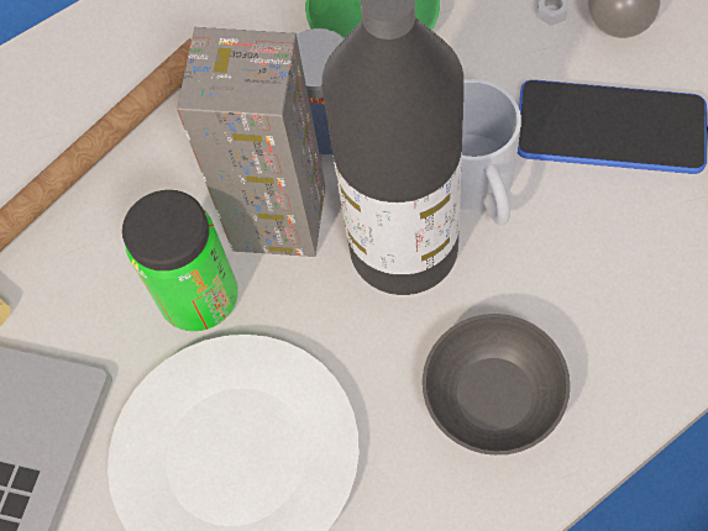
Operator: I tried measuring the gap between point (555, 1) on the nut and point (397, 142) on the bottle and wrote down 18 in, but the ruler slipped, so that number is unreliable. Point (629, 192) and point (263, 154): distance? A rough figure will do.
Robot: About 13 in
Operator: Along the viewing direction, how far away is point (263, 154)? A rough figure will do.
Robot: About 29 in
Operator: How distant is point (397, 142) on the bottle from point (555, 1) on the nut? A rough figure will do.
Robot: About 15 in
